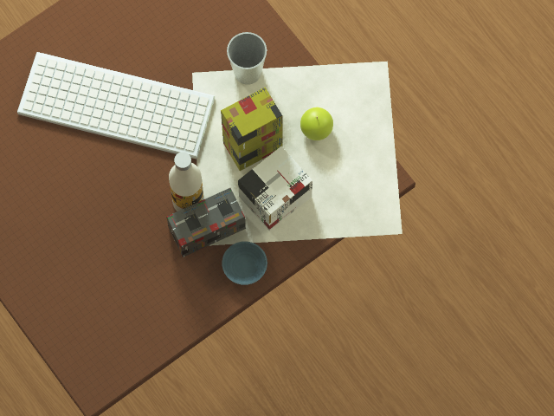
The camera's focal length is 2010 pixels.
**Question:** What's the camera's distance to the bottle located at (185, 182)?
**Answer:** Looks like 365 centimetres.

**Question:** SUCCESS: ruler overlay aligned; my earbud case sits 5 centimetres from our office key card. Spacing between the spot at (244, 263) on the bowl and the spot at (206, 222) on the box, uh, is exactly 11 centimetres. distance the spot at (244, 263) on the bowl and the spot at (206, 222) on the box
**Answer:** I get 11 centimetres.

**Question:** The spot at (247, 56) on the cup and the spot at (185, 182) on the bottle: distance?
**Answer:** I get 35 centimetres.

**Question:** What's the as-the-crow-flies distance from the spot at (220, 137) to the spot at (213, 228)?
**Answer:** I get 21 centimetres.

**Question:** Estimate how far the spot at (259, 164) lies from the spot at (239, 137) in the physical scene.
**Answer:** It comes to 9 centimetres.

